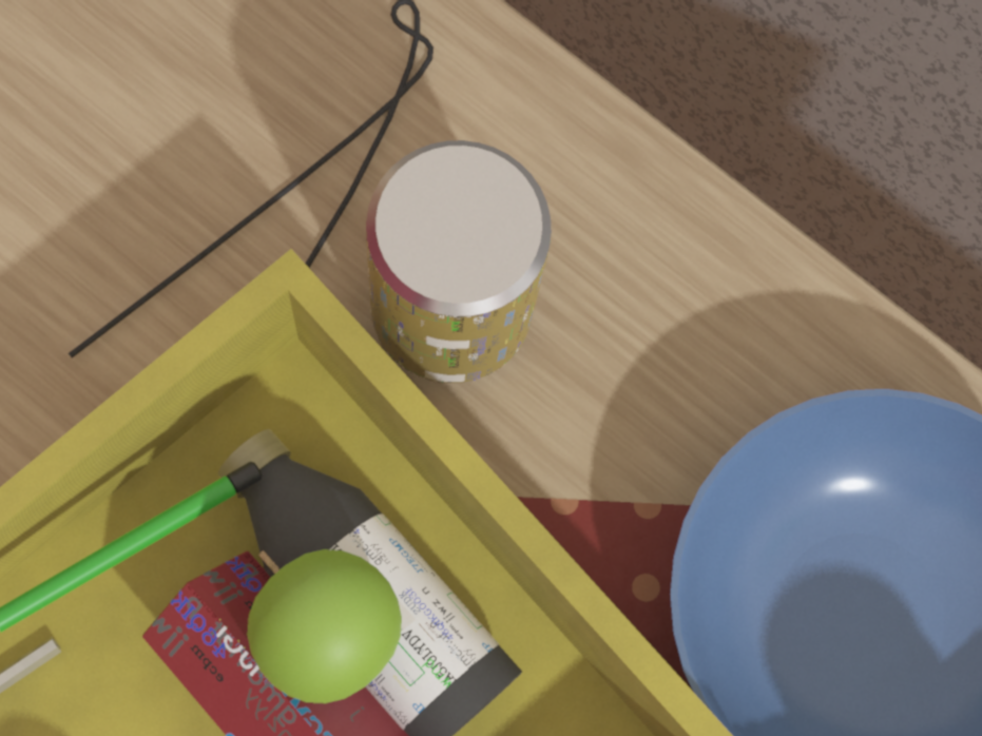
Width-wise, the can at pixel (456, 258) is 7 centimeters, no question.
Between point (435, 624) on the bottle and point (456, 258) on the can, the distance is 14.9 centimeters.
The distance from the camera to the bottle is 68.9 centimeters.
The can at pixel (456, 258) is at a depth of 66.4 centimeters.
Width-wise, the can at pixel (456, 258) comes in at 7 centimeters.
